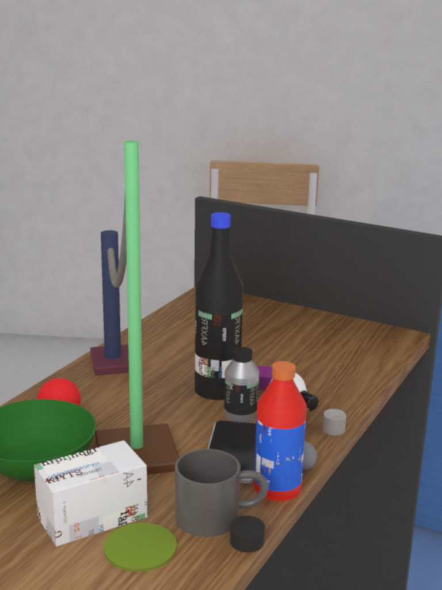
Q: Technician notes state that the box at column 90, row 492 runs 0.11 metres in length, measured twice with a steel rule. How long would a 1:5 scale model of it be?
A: 0.022 metres.
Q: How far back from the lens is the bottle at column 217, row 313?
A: About 1.036 metres.
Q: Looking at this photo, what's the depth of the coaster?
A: About 0.805 metres.
